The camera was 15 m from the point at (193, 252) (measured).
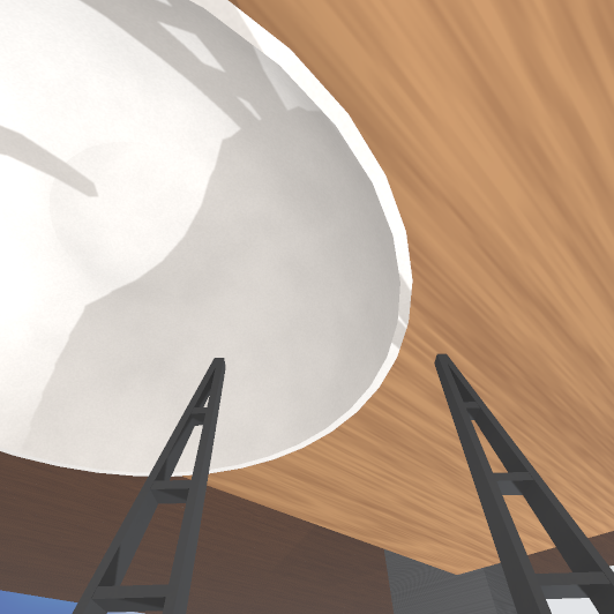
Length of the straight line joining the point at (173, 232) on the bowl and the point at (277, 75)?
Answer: 7.7 cm
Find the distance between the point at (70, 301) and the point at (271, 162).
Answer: 10.2 cm
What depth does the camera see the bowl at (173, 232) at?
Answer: 14.4 cm
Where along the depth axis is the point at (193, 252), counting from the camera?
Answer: I think there's been a mix-up: it looks like 15 cm, not 15 m.
